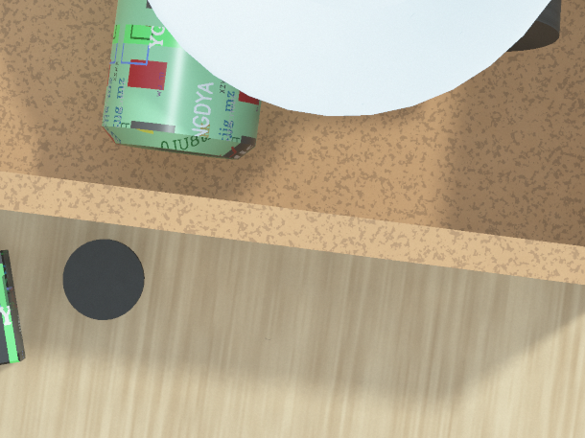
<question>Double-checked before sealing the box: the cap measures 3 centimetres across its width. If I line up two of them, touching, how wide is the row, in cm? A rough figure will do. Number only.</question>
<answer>6</answer>
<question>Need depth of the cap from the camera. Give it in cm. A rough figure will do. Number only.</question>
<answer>103</answer>
